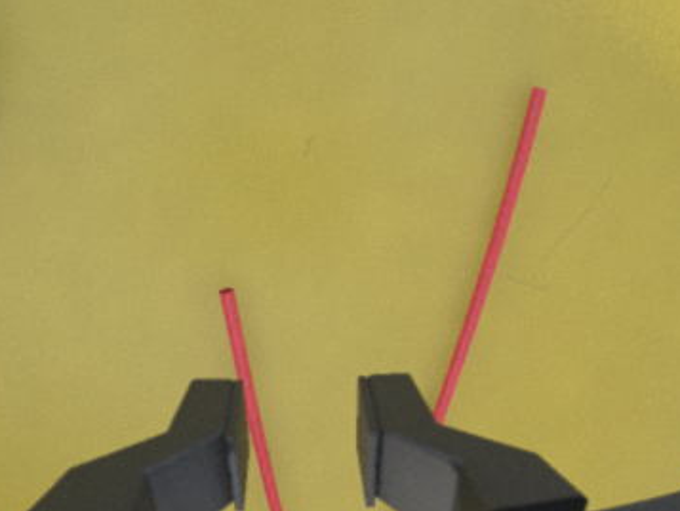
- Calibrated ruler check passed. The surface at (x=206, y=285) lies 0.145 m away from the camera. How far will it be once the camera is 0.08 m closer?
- That comes to 0.065 m.
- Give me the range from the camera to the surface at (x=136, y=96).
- It's 0.128 m away.
